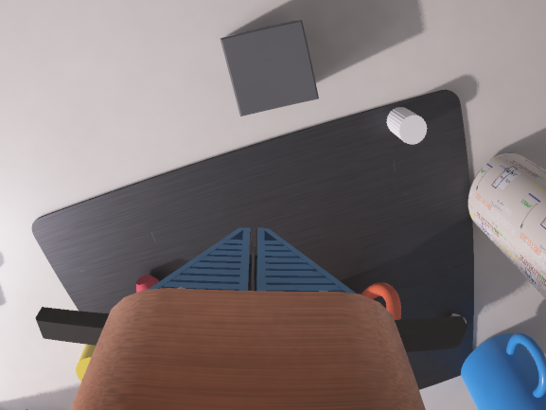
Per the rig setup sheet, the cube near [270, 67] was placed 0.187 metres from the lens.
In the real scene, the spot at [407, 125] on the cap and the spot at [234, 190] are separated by 0.11 metres, point to point.
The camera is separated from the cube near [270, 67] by 0.187 metres.
